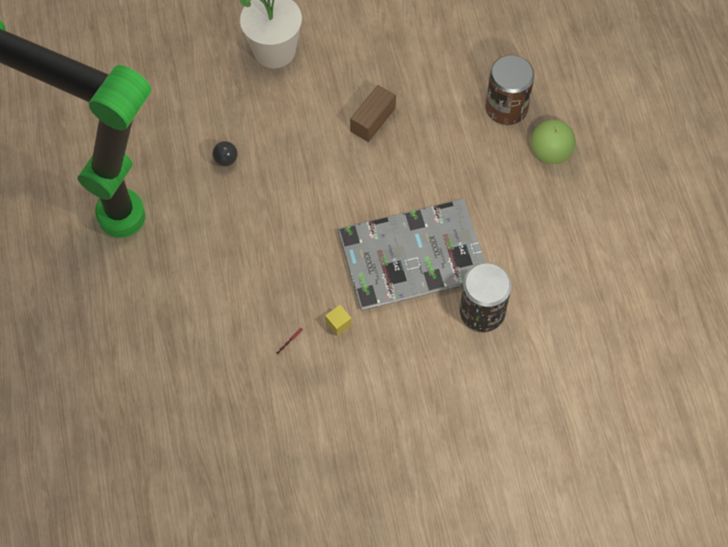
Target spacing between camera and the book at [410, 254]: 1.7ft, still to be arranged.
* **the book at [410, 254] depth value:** 7.3ft.
